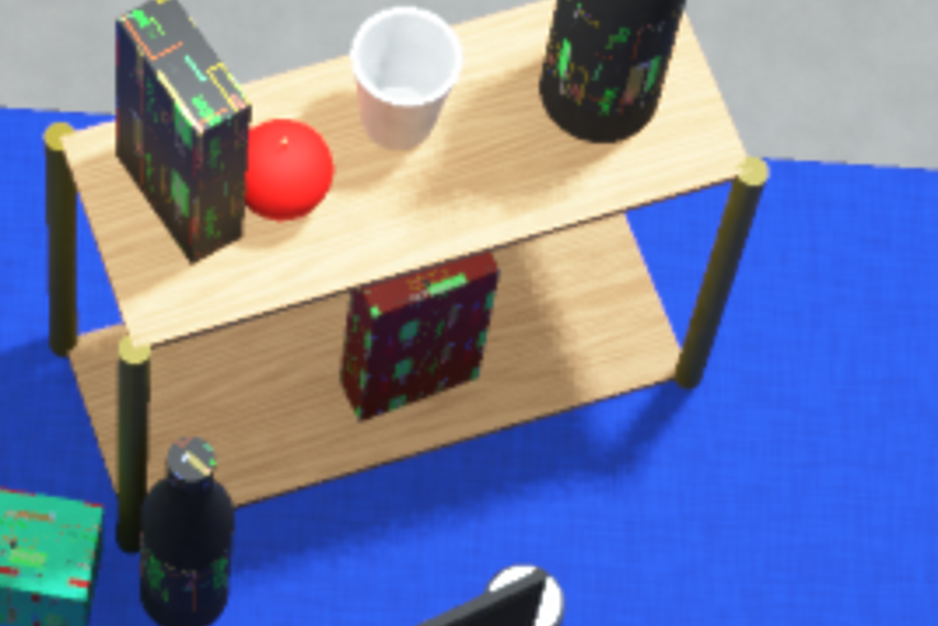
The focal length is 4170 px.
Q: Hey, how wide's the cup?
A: about 0.06 metres
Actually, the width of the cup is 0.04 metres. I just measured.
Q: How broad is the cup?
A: 0.04 metres
